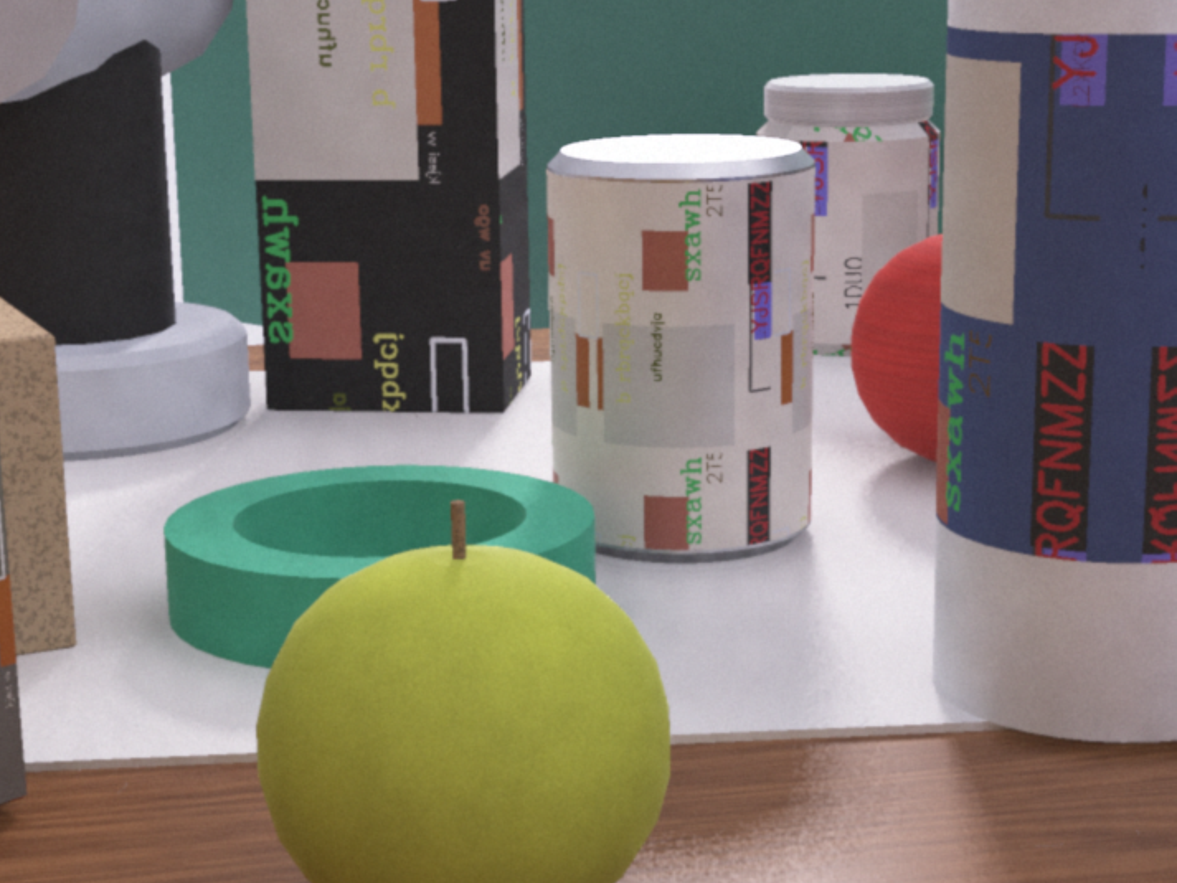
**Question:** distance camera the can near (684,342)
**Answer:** about 623 mm

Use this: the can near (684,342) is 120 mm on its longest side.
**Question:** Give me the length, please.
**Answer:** 120 mm

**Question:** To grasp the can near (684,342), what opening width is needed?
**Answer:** about 72 mm

